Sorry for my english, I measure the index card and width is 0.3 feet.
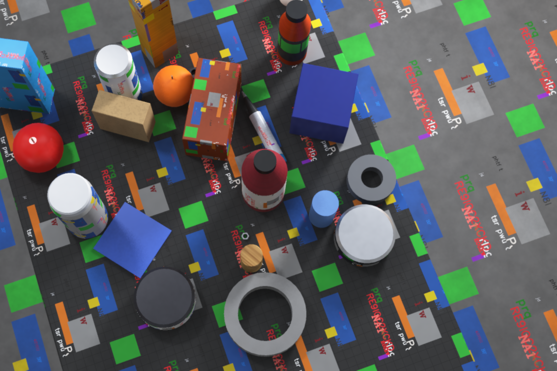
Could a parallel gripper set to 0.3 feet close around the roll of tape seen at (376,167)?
yes
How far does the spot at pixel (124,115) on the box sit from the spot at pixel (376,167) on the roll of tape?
1.2 feet
